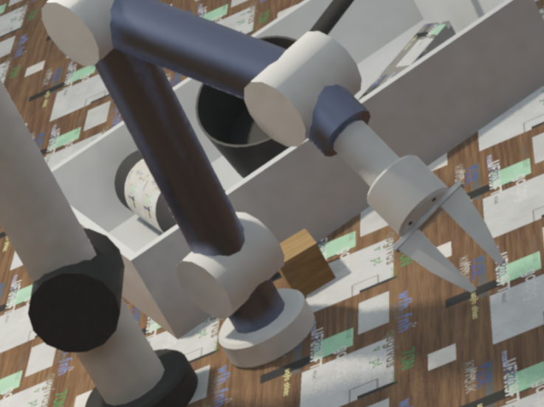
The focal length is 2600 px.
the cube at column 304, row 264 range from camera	3.05 m
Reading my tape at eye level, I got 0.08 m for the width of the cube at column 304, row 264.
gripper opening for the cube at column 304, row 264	0.08 m
